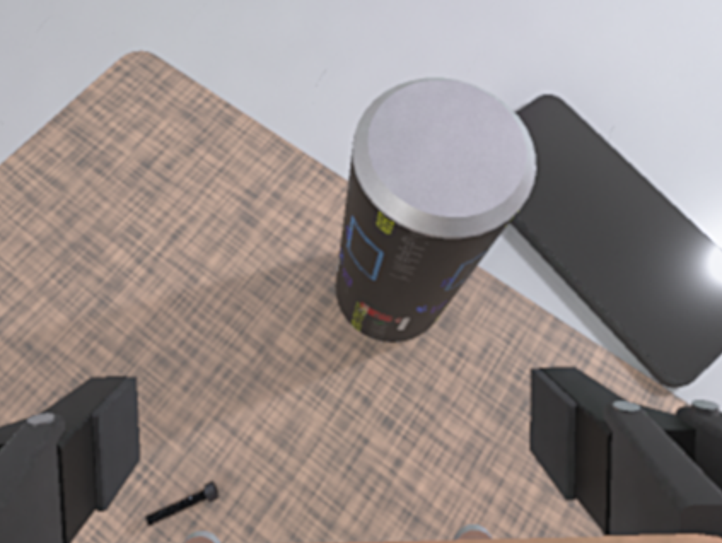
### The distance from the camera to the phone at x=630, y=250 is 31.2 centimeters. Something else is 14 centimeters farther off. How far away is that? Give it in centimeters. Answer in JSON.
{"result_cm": 45.2}

